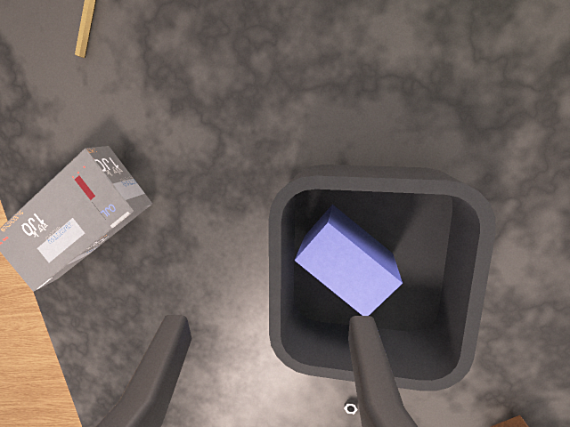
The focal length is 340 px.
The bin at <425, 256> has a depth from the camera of 25.1cm.
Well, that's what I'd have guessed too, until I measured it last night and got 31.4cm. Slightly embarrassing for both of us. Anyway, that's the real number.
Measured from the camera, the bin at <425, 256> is 31.4cm away.
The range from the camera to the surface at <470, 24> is 26.7cm.
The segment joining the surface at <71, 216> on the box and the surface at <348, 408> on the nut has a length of 34.8cm.
